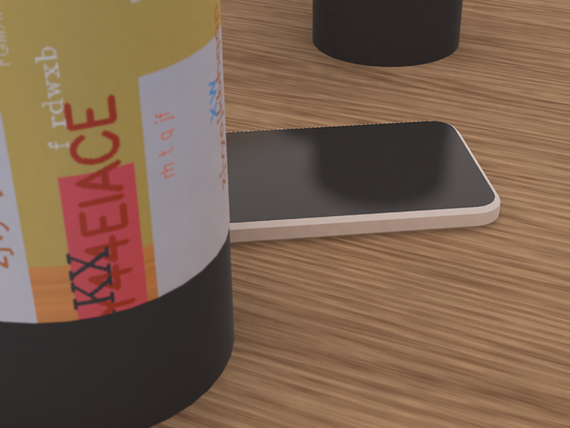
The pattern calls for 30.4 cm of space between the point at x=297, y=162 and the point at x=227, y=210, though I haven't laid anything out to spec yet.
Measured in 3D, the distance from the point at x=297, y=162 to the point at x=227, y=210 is 10.9 cm.
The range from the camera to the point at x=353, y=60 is 47.1 cm.
